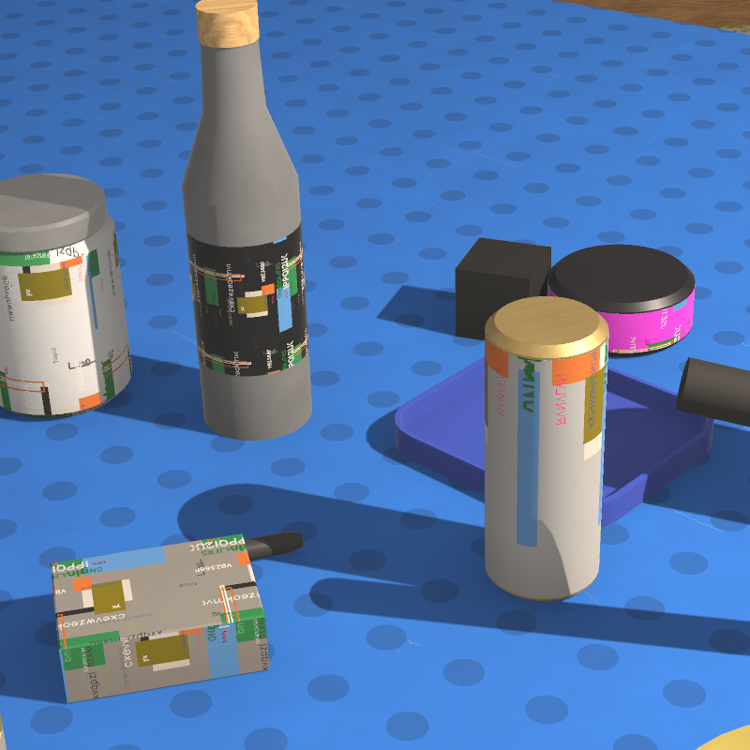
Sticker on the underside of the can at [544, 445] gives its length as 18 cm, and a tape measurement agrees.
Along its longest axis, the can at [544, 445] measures 18 cm.
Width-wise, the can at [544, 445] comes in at 7 cm.
